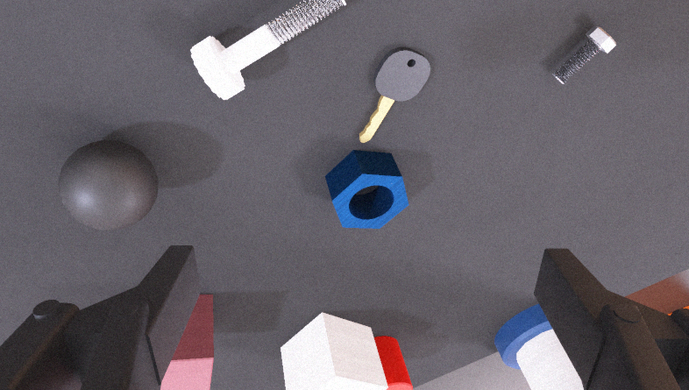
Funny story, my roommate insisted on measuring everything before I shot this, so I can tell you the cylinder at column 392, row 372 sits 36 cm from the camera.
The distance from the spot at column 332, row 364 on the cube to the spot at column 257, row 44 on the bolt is 21.8 cm.
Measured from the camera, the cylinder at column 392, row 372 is 36 cm away.
